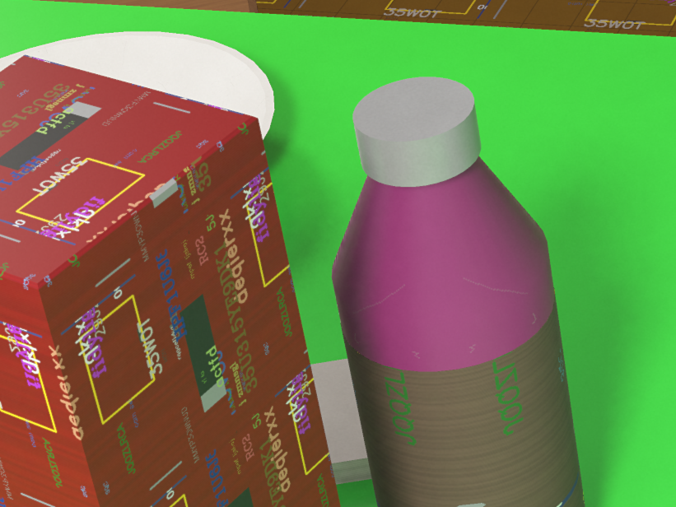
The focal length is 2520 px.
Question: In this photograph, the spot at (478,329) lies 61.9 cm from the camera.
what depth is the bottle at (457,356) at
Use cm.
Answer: 62.2 cm from the camera.

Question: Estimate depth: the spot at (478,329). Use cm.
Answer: I'll go with the given 61.9 cm.

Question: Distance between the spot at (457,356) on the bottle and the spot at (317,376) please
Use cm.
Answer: 15 cm

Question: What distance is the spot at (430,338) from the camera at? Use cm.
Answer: Depth: 61.9 cm.

